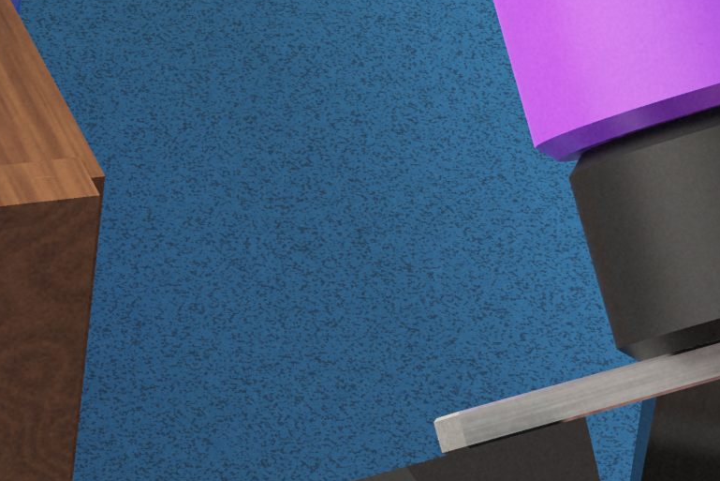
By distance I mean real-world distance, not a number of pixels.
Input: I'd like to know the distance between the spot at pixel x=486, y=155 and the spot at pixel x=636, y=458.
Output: 14.4 inches.
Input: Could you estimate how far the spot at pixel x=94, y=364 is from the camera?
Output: 55.2 inches.
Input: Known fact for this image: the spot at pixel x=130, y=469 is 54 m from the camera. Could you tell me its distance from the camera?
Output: That 54 m doesn't fit this picture. I'd estimate 53.7 inches.
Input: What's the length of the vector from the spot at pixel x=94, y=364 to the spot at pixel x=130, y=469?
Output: 2 inches.
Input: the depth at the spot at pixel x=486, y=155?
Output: 60 inches.
